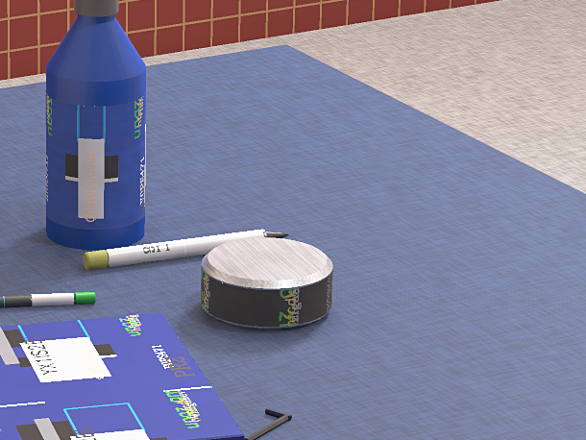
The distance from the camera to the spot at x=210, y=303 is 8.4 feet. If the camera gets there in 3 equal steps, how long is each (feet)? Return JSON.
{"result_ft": 2.8}

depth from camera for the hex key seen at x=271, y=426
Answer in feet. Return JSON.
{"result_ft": 7.7}

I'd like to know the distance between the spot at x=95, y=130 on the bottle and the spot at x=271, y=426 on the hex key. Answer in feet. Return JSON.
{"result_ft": 1.5}

